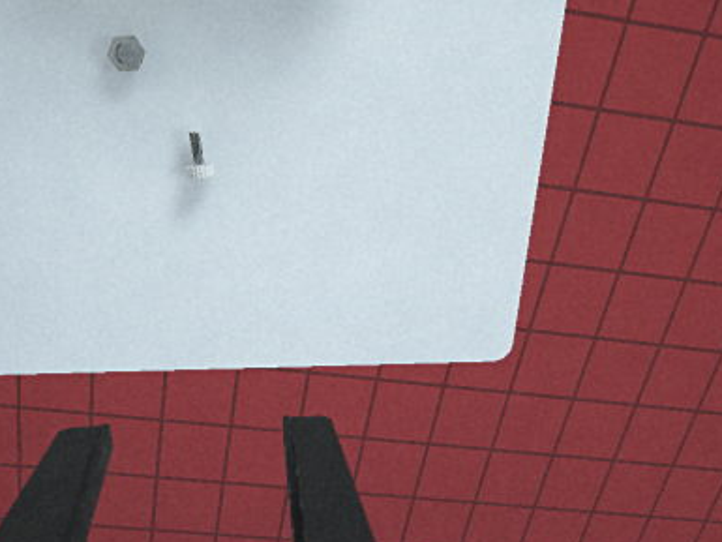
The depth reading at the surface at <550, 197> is 42.1cm.
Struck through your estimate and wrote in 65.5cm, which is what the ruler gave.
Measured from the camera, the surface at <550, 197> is 65.5cm away.
